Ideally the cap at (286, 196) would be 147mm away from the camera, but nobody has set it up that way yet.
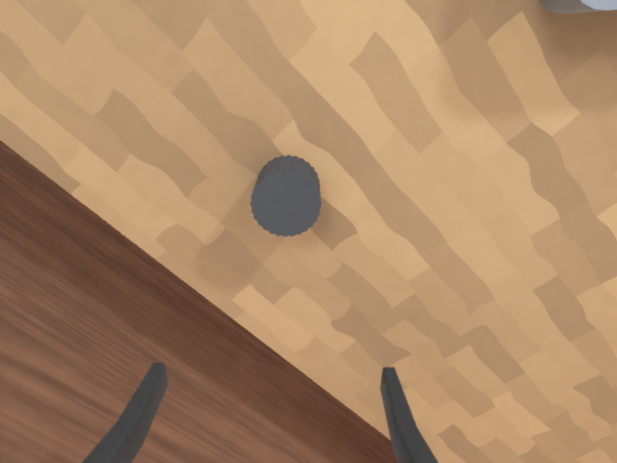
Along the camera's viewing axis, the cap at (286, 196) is 197mm out.
